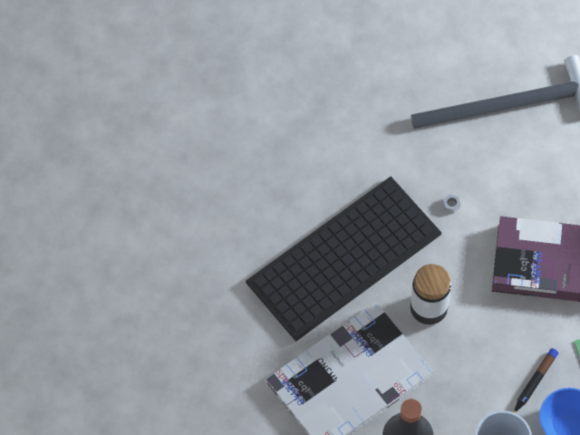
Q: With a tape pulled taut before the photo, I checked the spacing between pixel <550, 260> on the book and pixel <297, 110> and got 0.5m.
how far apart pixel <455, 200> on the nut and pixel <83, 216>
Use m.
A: 0.61m
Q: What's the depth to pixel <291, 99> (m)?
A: 3.84m
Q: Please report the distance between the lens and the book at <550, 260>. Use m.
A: 3.68m
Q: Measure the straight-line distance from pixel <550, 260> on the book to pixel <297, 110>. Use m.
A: 0.5m
